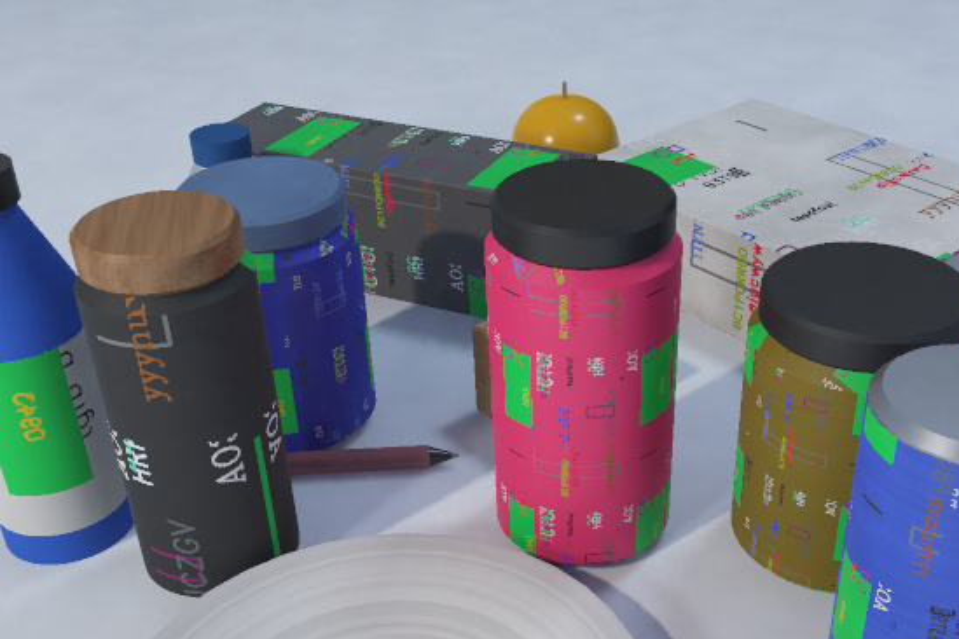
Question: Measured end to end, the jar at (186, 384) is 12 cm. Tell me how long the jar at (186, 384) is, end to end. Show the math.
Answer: True size = 12.0 cm (as stated)
Answer: 12.0 cm
